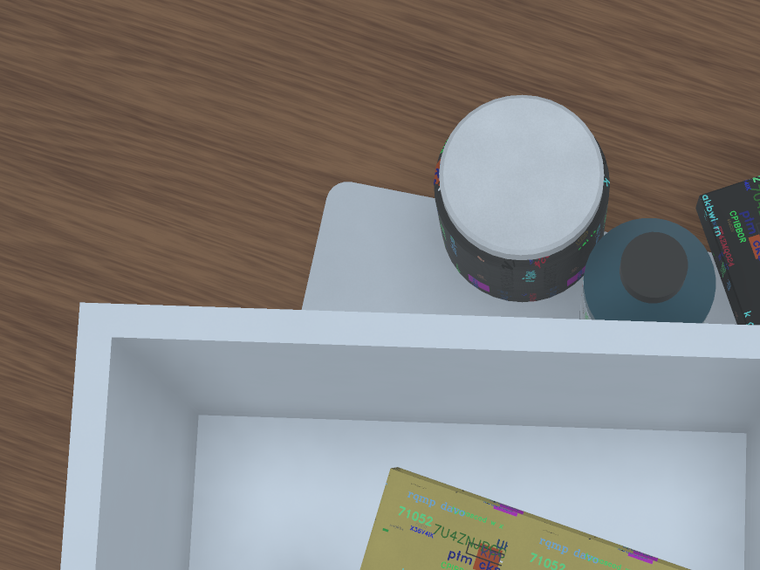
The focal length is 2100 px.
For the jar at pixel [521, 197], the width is 8.1 cm.
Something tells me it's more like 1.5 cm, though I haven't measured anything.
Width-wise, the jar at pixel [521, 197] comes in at 8.1 cm.
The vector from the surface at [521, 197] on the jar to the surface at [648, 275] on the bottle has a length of 7.5 cm.
